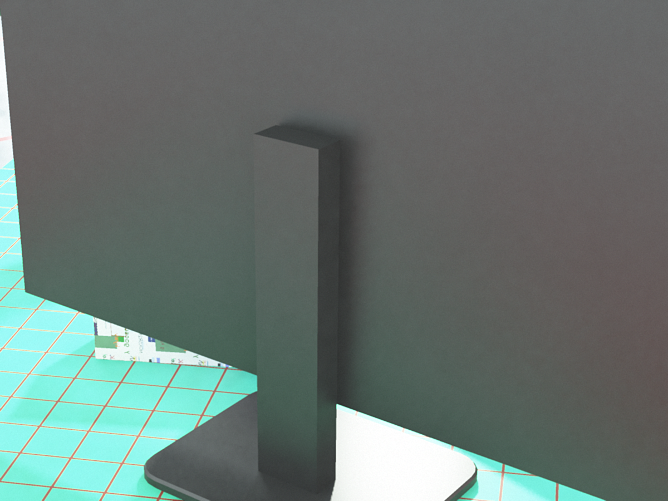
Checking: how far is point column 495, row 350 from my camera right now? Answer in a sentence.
The camera is separated from point column 495, row 350 by 89.8 cm.
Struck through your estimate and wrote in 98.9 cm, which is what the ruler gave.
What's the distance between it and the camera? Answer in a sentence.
The distance between the lens and point column 495, row 350 is 98.9 cm.
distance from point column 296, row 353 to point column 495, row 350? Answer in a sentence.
The distance from point column 296, row 353 to point column 495, row 350 is 16.7 cm.
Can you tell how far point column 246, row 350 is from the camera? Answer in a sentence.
Relative to the camera, point column 246, row 350 sits at a depth of 114.1 cm.
